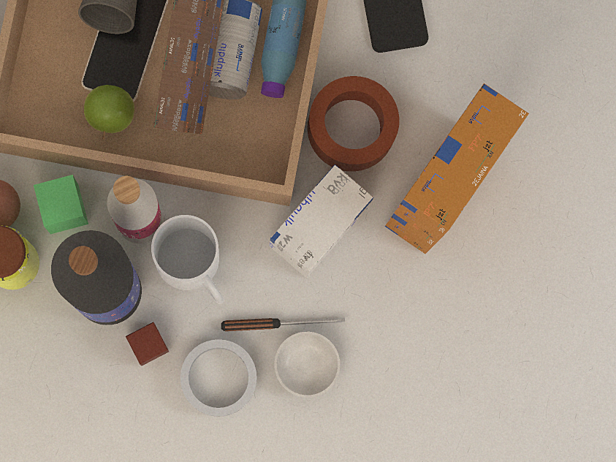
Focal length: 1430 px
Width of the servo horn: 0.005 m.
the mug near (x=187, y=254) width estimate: 0.08 m
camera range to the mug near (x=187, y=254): 1.85 m
